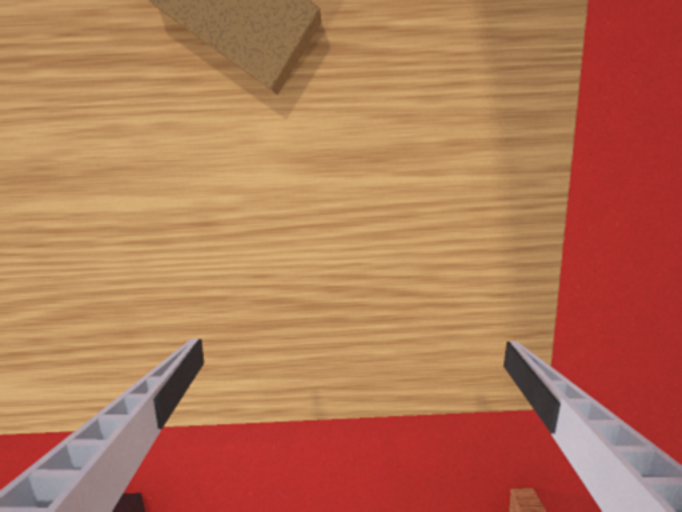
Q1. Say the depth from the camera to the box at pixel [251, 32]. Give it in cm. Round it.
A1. 22 cm from the camera.

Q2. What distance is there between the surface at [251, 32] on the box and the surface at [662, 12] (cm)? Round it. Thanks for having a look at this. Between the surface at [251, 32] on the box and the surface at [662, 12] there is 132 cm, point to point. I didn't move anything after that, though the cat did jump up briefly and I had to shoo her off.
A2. I get 132 cm.

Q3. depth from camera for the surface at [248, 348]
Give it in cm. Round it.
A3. The camera is 30 cm from the surface at [248, 348].

